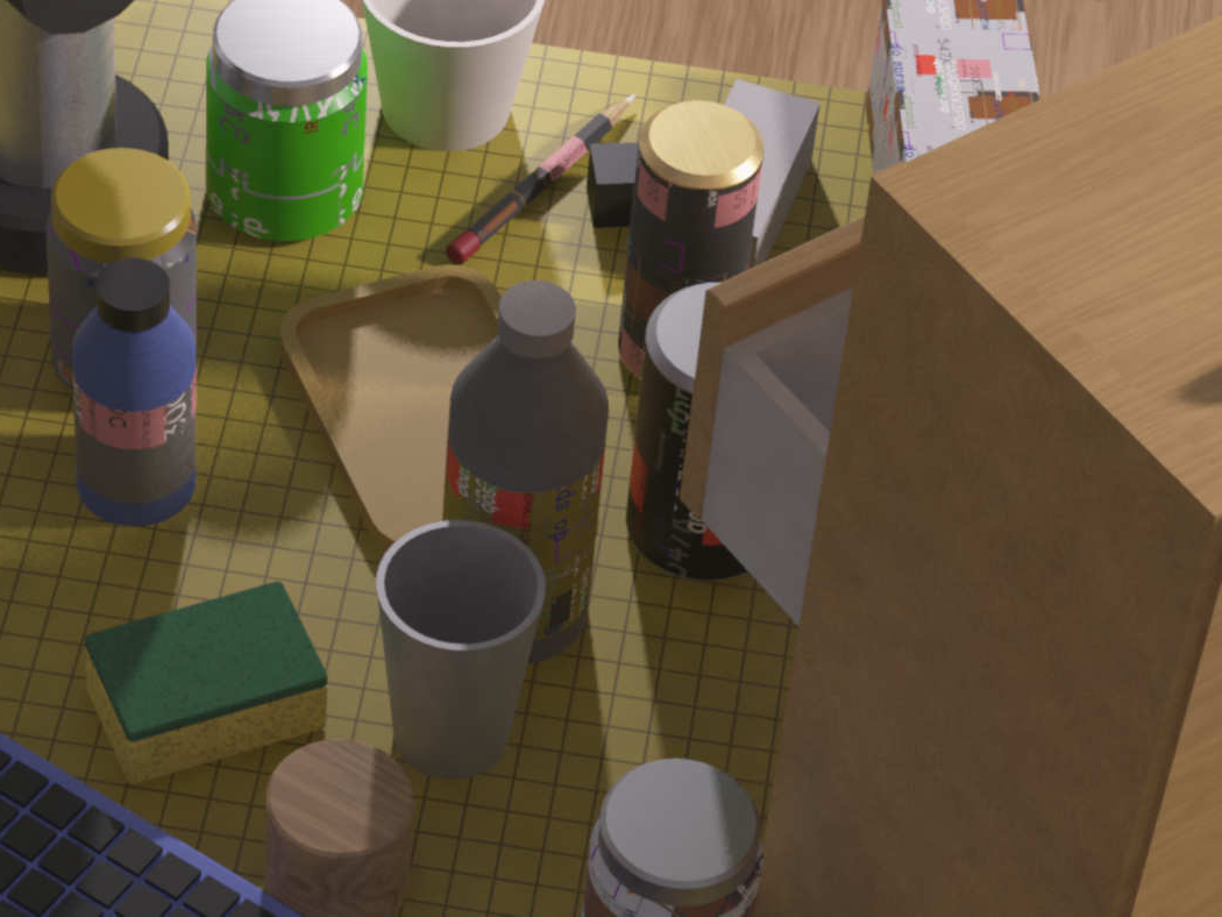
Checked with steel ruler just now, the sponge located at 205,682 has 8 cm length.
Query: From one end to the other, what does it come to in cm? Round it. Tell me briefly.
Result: Based on your figure, 8 cm.
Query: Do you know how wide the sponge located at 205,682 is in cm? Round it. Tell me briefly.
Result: 6 cm
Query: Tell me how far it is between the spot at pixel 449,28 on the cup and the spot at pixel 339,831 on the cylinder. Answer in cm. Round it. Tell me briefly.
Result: I get 44 cm.
